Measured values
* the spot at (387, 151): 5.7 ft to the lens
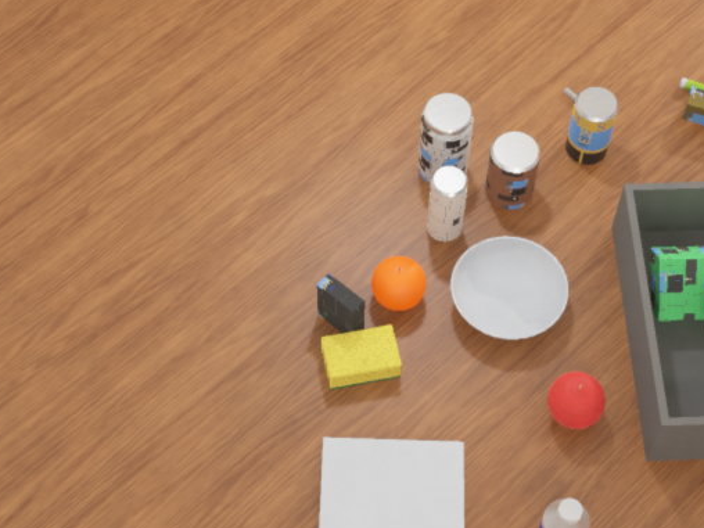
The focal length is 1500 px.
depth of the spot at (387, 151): 5.7 ft
